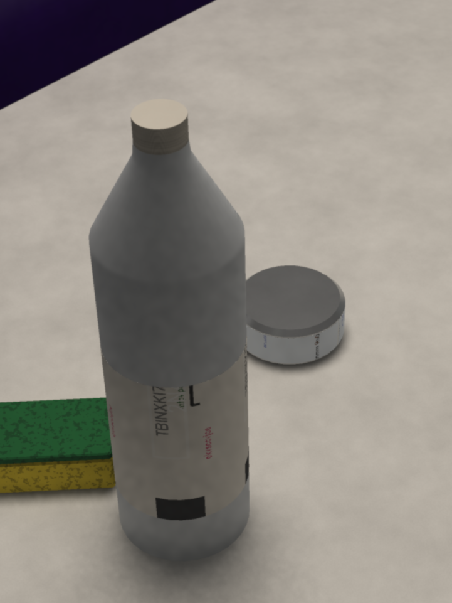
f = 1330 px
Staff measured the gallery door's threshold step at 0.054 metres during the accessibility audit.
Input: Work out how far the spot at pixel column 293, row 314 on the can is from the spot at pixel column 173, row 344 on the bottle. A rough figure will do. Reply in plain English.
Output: Somewhere around 0.27 metres.
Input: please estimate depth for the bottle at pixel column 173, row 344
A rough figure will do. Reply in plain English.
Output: About 0.74 metres from the camera.
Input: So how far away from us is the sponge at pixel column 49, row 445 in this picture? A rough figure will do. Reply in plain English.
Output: Roughly 0.9 metres.
